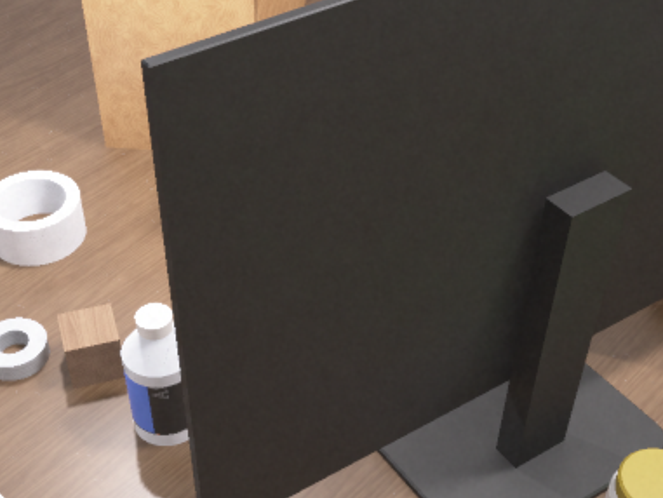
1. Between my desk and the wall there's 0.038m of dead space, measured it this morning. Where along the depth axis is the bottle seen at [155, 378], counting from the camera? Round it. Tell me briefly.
The z-distance from the camera to the bottle seen at [155, 378] is 0.83m.
